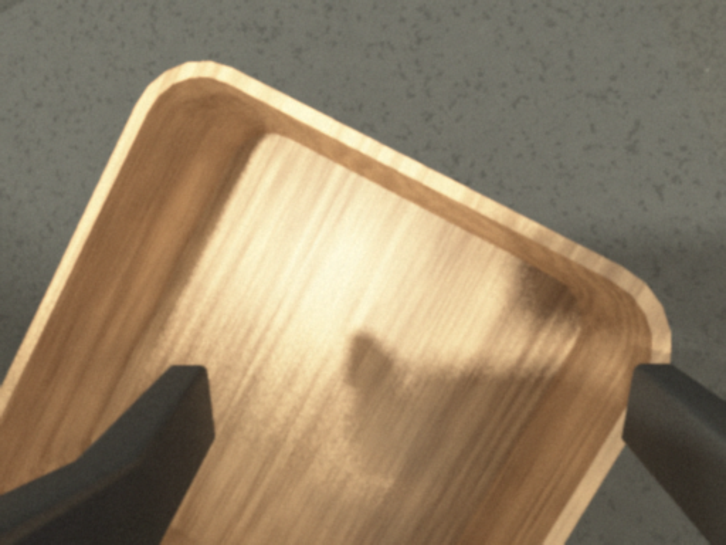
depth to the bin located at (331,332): 18.5 centimeters
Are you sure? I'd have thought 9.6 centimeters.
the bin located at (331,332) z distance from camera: 18.5 centimeters
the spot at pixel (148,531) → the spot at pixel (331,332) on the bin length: 11.7 centimeters
